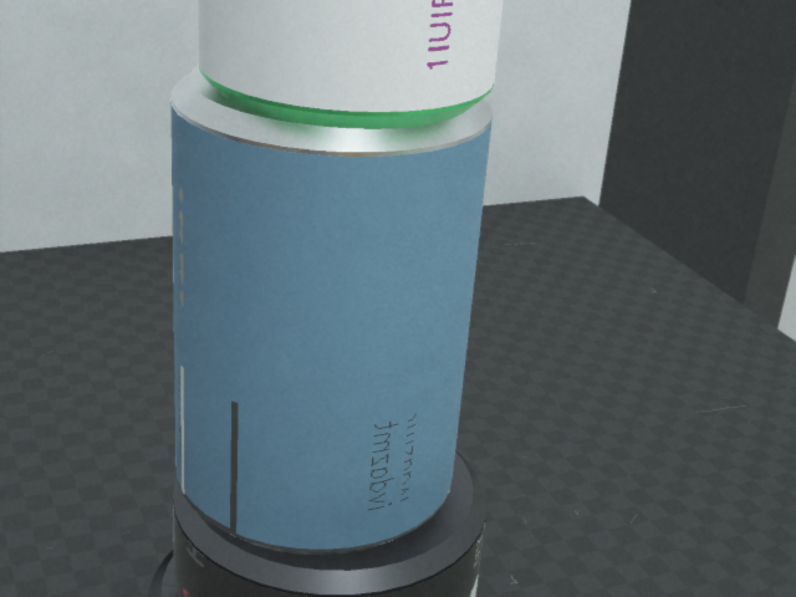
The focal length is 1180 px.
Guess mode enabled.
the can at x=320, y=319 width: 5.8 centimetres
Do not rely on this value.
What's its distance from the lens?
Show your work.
Physical size: about 7.1 cm
Opposite edges: (173, 301), (468, 334)
Size in the image = sqrt((468 - 173)^2 + (334 - 301)^2) = 297 px
Distance = focal length * physical size / size in the image = 1180 * 7.1 / 297 = 28.2 cm
